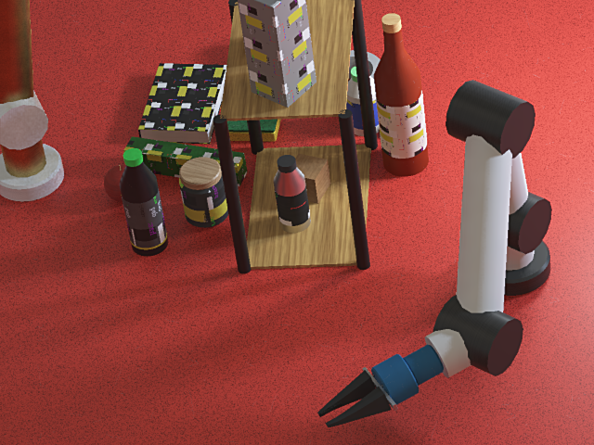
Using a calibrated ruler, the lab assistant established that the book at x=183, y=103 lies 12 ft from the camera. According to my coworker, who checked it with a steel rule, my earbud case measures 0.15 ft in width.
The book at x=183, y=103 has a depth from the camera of 12 ft.
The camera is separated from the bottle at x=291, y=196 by 11.2 ft.
